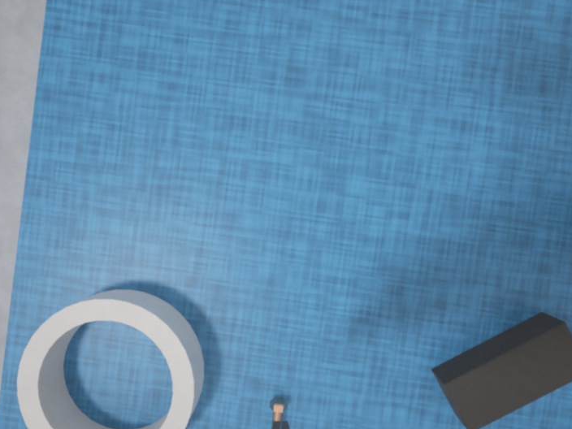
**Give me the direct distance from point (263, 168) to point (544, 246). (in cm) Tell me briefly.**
approx 17.4 centimeters

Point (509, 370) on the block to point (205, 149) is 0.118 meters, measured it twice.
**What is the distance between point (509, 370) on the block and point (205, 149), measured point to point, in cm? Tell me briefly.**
It's 11.8 centimeters.

